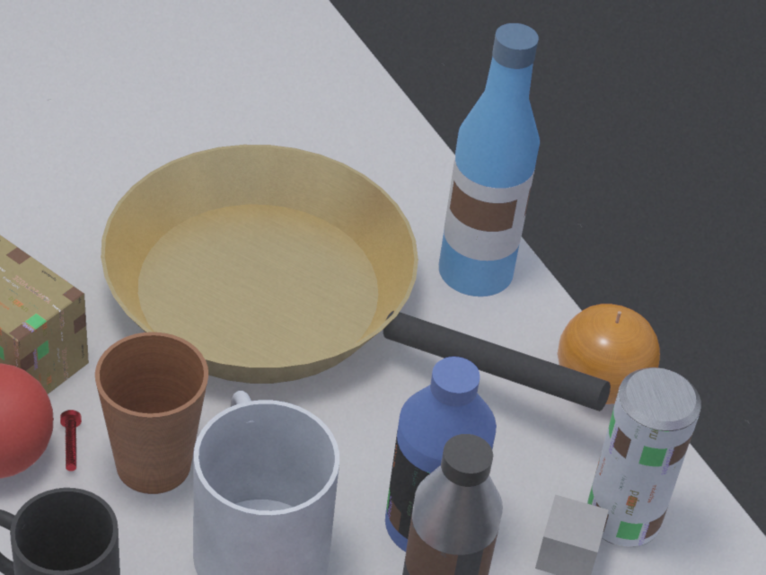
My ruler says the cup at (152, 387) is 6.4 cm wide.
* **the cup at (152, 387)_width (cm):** 6.4
